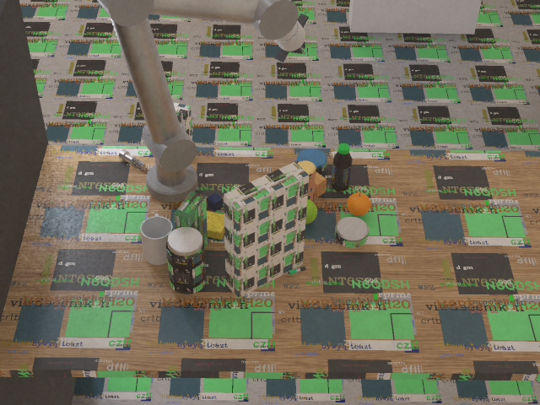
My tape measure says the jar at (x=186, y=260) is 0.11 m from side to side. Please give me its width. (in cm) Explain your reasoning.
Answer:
Physical span = 11.0 cm (from the question)
No estimate is needed, so the answer is 11.0 cm.
